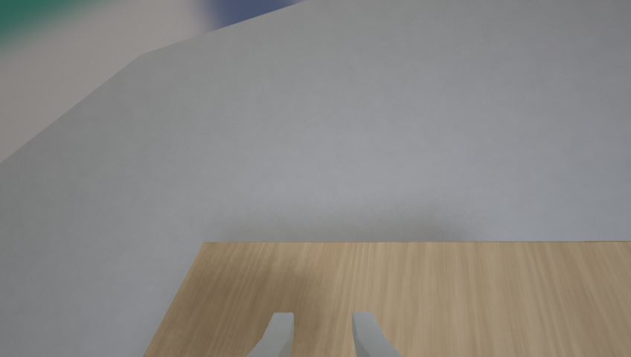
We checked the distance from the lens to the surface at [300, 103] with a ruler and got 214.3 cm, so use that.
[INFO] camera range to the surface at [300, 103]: 214.3 cm
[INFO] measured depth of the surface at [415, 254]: 26.1 cm
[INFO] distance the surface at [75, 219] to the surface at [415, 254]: 244.1 cm
